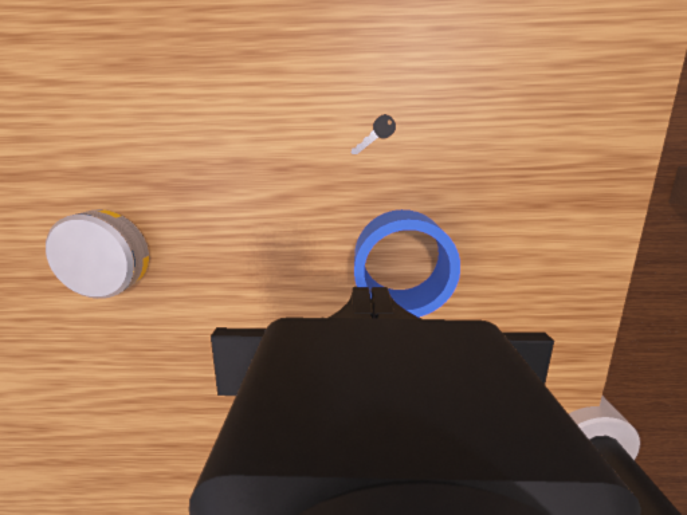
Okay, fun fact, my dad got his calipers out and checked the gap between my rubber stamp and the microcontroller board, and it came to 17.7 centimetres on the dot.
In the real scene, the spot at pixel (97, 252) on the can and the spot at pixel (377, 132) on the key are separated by 28.5 centimetres, point to point.
